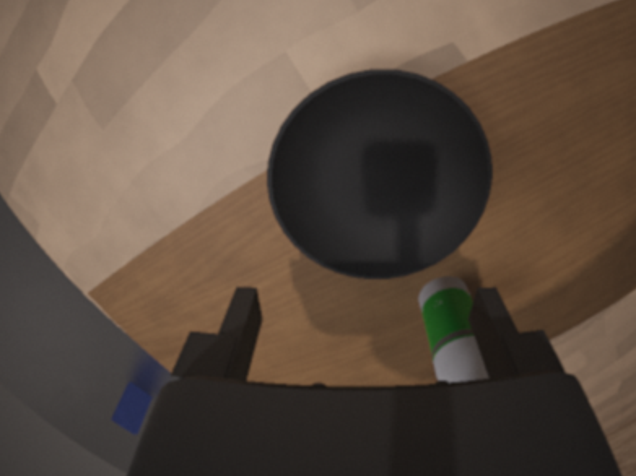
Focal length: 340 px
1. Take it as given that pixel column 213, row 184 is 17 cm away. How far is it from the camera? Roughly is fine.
17 cm
